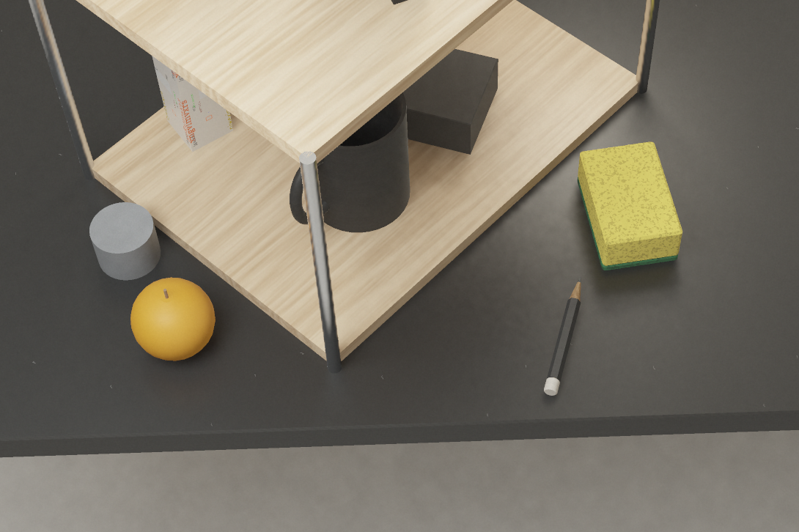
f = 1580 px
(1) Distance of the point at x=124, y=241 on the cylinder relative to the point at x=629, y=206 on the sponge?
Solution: The distance is about 41cm.
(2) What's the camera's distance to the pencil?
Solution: Maybe 126cm.
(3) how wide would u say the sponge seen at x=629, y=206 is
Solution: Roughly 7cm.
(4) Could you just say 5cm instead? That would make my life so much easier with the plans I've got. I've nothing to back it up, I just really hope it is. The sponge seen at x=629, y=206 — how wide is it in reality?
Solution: The sponge seen at x=629, y=206: about 7cm.
